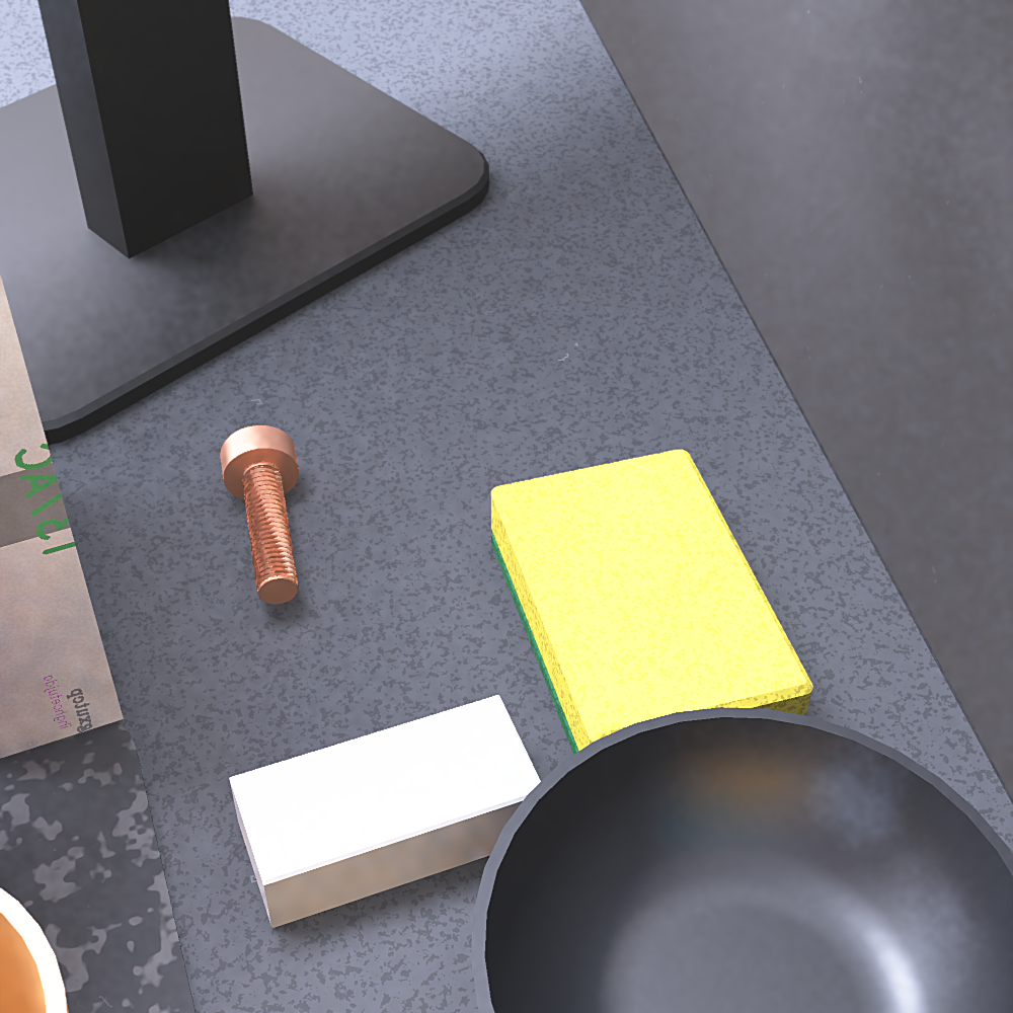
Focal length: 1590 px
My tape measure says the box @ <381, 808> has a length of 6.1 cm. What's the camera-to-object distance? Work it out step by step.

True span = 6.1 cm (your figure)
Edges: (248, 853), (531, 763)
Apparent span = √((531 − 248)² + (853 − 763)²) = 297 px
Distance from the camera = focal length × true span / apparent span = 1590 × 6.1 / 297 = 32.7 cm
